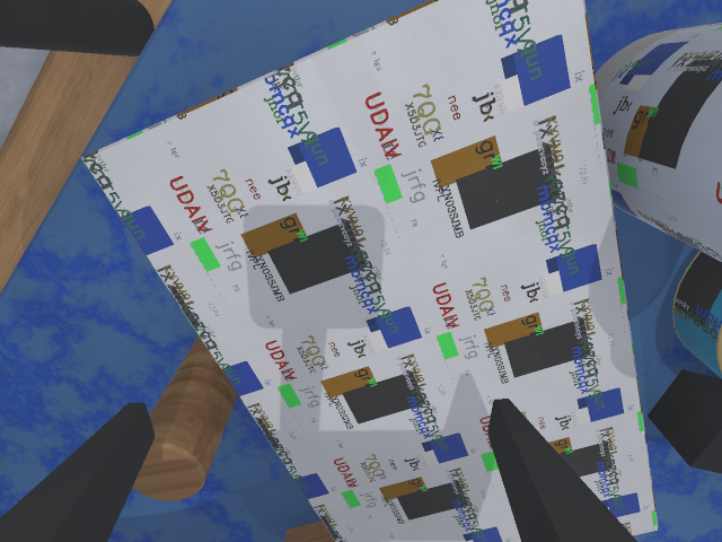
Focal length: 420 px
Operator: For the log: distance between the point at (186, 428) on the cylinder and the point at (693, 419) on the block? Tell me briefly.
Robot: ~22.2cm
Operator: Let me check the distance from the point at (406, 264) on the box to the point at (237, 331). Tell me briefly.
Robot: Around 6.3cm, point to point.
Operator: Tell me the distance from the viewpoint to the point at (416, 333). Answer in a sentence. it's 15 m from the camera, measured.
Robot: I think there's been a mix-up: it looks like 14.6cm, not 15 m.
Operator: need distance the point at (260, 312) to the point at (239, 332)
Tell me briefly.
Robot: Somewhere around 1.1cm.
